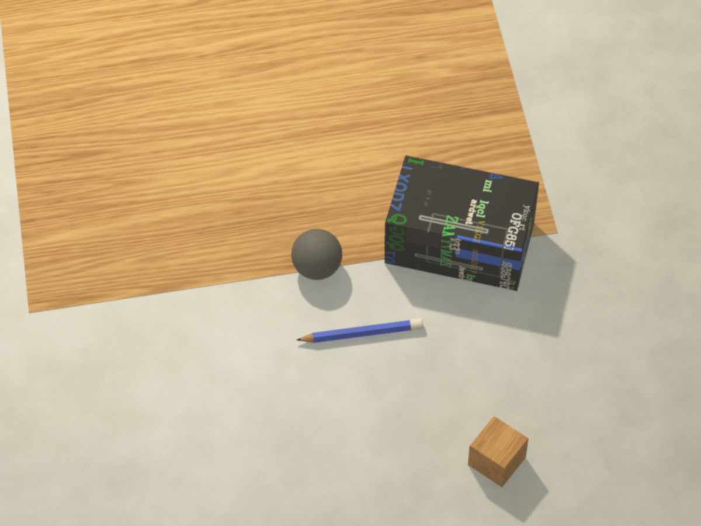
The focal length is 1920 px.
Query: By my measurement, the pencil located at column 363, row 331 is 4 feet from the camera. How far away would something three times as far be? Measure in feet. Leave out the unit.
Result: 12
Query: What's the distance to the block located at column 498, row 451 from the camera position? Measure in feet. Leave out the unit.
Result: 4
